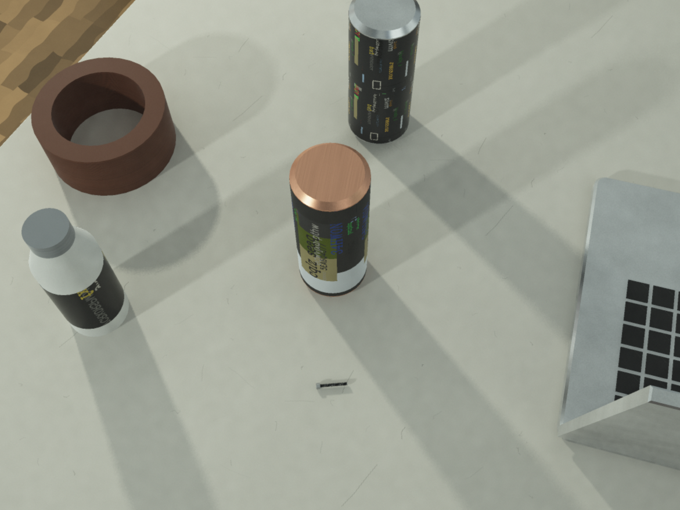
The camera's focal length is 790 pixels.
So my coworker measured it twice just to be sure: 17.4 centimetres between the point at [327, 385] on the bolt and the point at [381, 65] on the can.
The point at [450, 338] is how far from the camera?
The camera sees the point at [450, 338] at a depth of 43.2 centimetres.
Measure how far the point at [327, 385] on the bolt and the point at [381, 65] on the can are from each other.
The point at [327, 385] on the bolt and the point at [381, 65] on the can are 17.4 centimetres apart.
